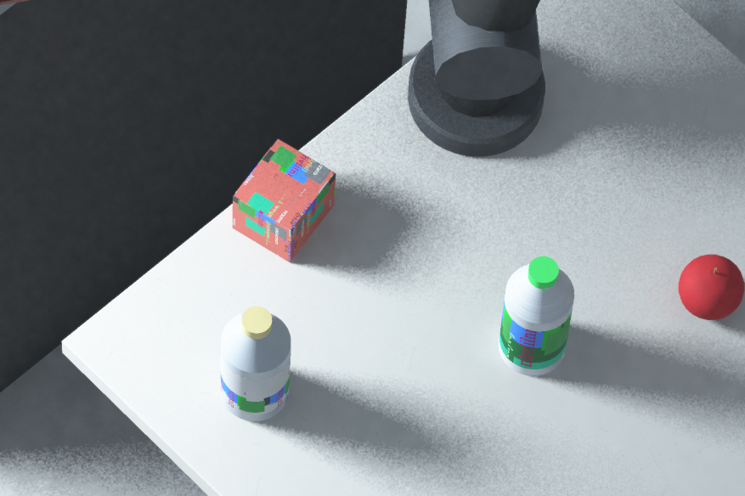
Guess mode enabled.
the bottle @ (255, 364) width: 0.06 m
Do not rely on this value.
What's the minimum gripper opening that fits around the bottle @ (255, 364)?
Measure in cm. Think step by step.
Distance from the camera: about 441.6 cm
Edge pixels: (221, 362), (290, 364)
Span in the image = sqrt((290 - 221)^2 + (364 - 362)^2) = 69 px
Focal length: about 4460 px
Physical span = distance from the camera * span in the image / focal length = 441.6 * 69 / 4460 = 6.8 cm
